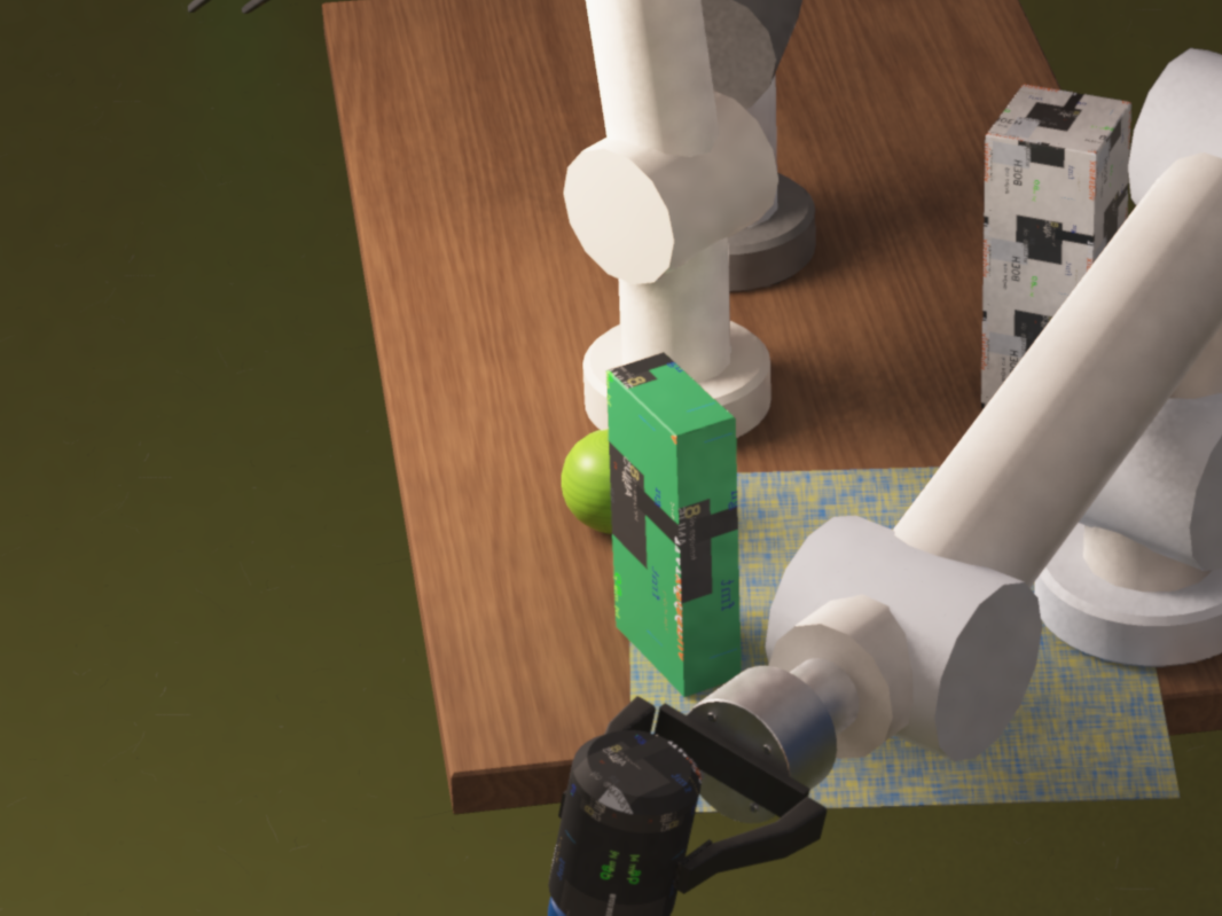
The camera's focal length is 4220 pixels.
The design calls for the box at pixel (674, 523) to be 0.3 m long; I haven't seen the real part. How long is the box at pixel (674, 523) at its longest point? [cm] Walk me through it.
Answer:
Distance from the camera ≈ 233.6 cm
Opposite edges: (668, 356), (682, 694)
Apparent span = √((682 - 668)² + (694 - 356)²) = 338 px
True span = distance from the camera · apparent span / focal length = 233.6 · 338 / 4220 = 18.7 cm
